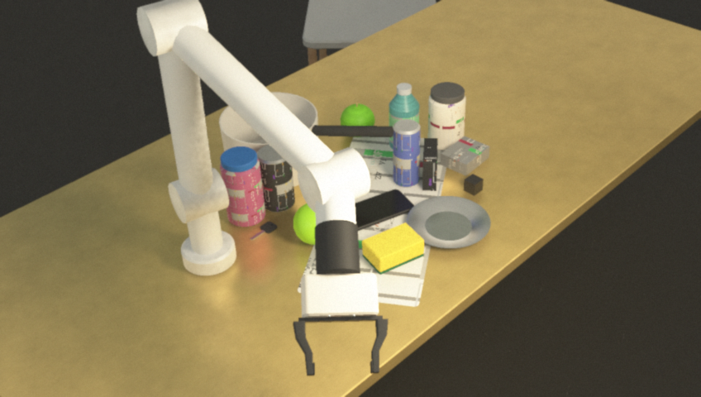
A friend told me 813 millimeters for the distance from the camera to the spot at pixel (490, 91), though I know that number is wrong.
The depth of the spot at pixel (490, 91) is 2008 millimeters.
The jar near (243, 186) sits 1571 millimeters from the camera.
